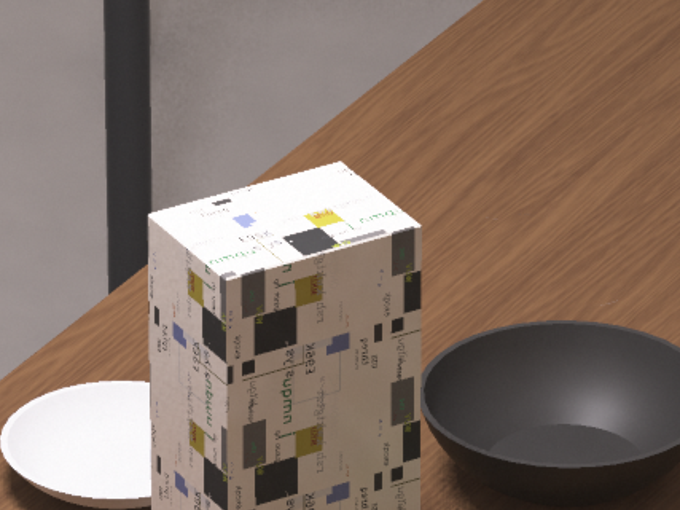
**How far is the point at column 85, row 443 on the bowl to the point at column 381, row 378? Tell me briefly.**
Somewhere around 0.2 metres.

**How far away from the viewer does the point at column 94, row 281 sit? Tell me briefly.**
About 4.84 metres.

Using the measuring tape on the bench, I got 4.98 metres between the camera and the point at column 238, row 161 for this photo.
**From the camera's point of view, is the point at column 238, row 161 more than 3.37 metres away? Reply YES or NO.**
YES.

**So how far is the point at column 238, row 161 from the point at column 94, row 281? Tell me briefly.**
Straight line: 0.18 metres.

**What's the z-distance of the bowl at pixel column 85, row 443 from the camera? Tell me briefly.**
The depth is 3.34 metres.

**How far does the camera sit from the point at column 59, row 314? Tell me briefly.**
The depth is 4.8 metres.

